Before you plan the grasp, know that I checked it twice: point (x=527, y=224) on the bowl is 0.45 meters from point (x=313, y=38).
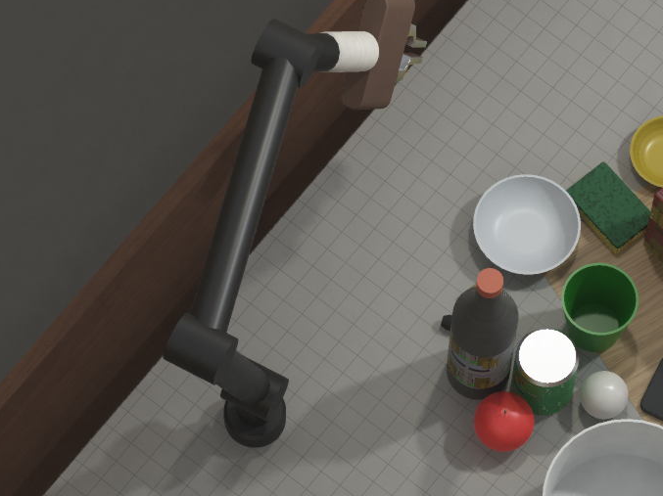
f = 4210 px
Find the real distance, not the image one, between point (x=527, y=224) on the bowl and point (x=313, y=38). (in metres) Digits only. 0.45
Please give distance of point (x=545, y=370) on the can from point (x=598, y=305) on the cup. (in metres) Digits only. 0.14
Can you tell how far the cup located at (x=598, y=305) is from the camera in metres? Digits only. 4.02
